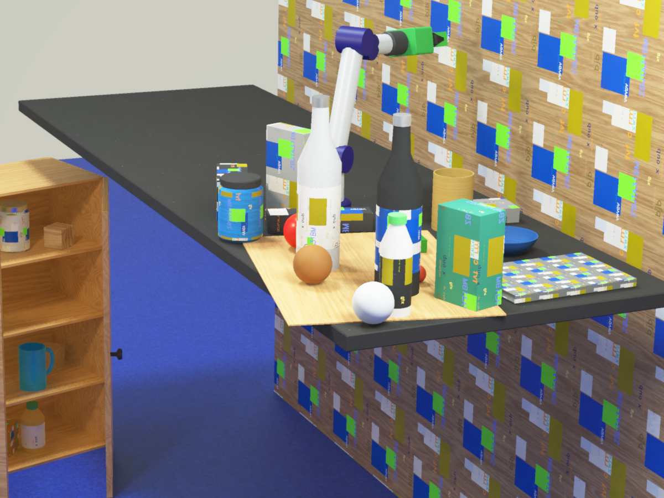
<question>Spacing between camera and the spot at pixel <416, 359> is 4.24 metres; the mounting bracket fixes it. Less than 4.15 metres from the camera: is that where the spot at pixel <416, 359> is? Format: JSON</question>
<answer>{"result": false}</answer>
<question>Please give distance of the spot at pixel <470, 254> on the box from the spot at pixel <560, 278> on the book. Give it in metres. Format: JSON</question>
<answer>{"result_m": 0.24}</answer>
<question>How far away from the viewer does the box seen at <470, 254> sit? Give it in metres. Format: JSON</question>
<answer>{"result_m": 2.92}</answer>
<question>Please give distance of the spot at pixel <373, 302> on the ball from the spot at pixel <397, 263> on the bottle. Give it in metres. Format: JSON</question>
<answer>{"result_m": 0.09}</answer>
